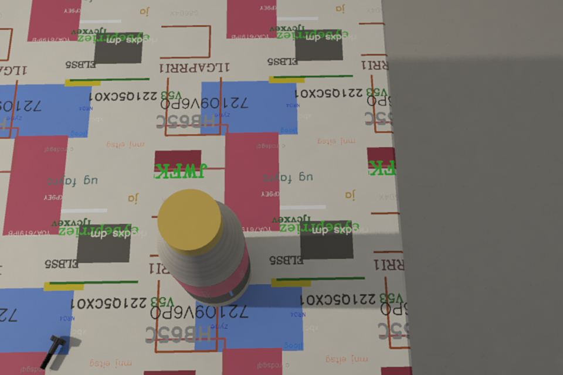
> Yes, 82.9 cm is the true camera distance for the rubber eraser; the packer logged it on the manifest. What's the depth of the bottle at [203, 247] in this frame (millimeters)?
About 295 millimetres.
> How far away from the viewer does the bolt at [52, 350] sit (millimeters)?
About 400 millimetres.
